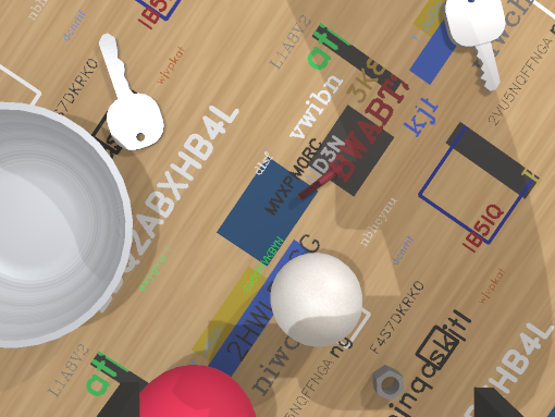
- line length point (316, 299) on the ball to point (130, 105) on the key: 0.12 m
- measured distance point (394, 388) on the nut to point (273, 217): 0.1 m
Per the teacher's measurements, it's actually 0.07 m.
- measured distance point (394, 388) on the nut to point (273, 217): 0.07 m
